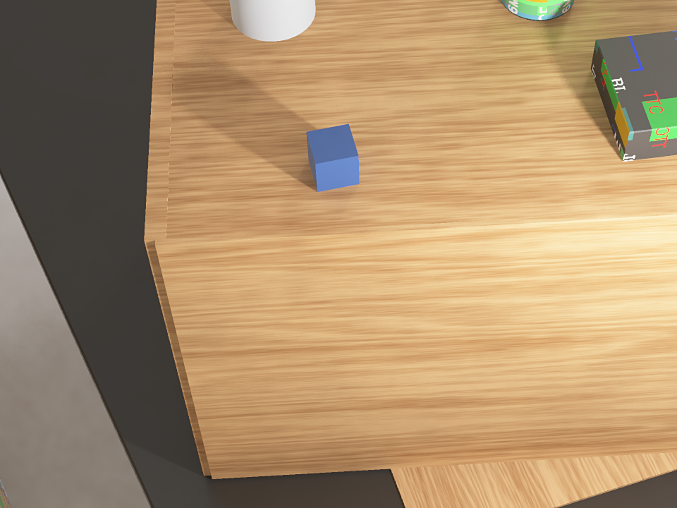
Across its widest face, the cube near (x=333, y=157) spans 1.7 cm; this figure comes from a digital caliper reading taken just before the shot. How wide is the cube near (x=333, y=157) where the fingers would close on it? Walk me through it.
Real span ≈ 1.7 cm (from the question)
There's nothing to calculate: the width is 1.7 cm.
